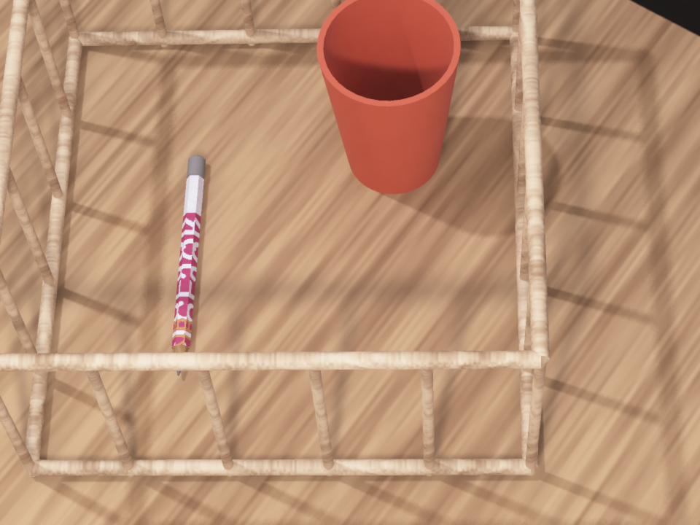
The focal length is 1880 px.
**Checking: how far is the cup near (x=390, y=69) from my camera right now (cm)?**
93 centimeters

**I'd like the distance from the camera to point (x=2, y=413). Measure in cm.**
81.6 centimeters

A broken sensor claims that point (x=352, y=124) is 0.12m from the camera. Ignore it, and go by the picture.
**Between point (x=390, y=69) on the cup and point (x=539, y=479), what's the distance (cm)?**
21.6 centimeters

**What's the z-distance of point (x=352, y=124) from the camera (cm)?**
88.4 centimeters

